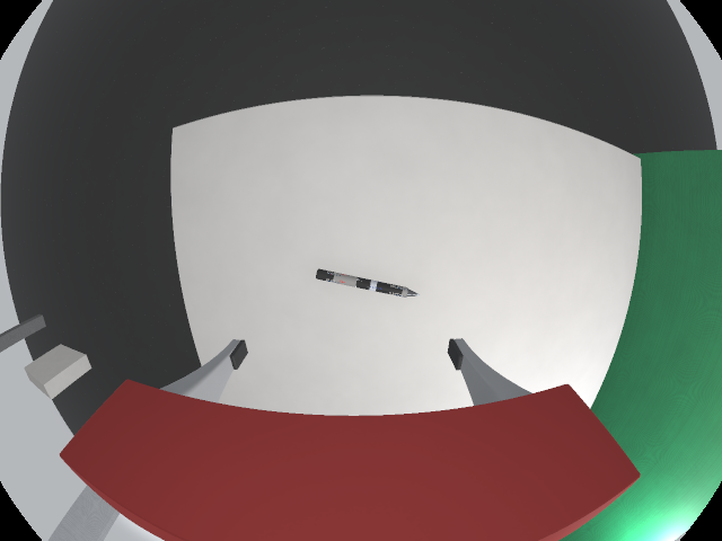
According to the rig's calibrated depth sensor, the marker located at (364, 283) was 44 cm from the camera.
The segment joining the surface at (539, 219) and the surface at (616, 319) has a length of 46 cm.
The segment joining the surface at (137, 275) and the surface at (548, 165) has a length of 212 cm.
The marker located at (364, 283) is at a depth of 44 cm.
